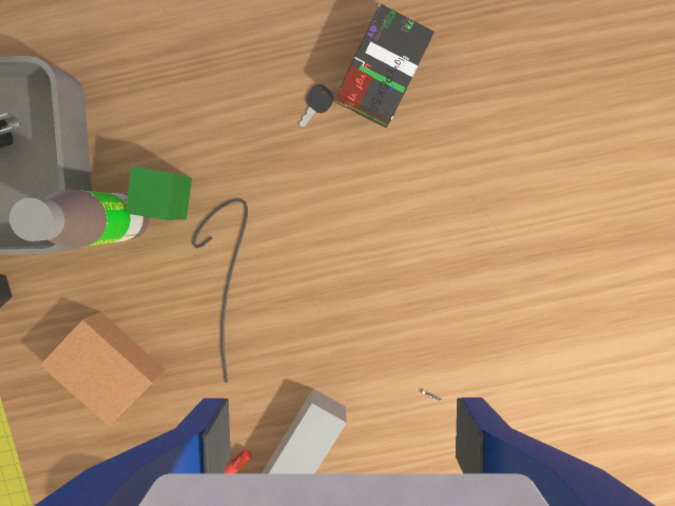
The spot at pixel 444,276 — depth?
About 43.7 centimetres.
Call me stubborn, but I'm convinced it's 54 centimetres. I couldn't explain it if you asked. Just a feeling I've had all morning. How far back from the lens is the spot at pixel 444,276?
That's 43.7 centimetres.
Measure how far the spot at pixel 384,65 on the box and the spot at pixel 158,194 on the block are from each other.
Roughly 23.2 centimetres in a straight line.
